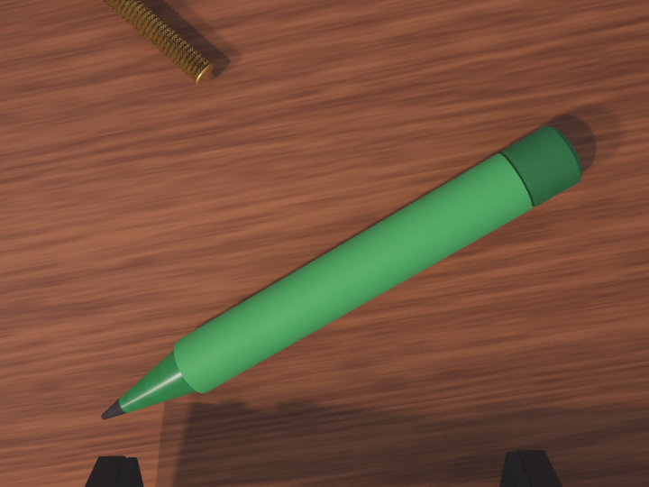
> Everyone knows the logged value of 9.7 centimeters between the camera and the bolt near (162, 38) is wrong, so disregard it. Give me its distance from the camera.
10.7 centimeters
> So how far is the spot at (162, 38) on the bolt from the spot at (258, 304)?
5.3 centimeters
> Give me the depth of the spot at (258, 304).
11.3 centimeters
